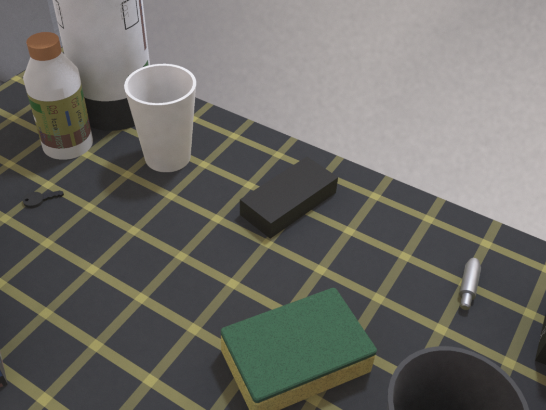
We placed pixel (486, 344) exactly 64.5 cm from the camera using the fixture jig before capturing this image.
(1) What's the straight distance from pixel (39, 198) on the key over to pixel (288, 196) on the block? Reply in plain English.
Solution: 29.7 cm
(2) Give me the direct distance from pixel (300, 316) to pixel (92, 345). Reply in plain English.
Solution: 20.6 cm
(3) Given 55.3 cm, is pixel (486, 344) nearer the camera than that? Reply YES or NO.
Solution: NO
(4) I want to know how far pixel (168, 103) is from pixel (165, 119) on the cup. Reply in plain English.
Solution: Straight line: 2.3 cm.
